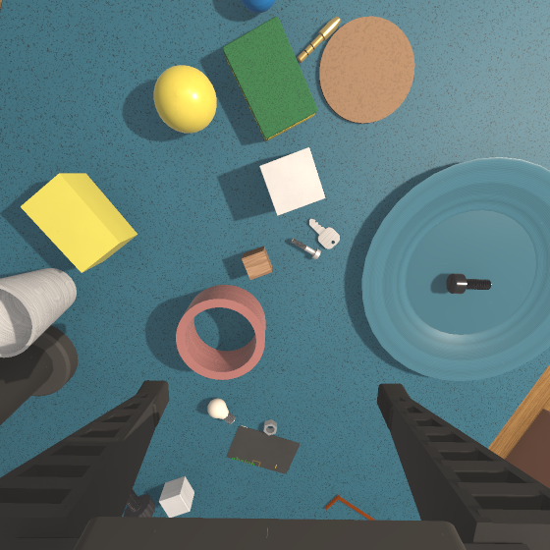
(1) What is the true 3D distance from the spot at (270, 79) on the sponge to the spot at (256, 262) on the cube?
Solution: approximately 0.176m
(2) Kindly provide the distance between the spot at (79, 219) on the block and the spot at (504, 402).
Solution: approximately 0.544m
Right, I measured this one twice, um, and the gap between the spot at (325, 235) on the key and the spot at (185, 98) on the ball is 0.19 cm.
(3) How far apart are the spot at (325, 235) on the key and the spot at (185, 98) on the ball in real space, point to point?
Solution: That 0.19 cm doesn't fit this picture. I'd estimate 0.192m.
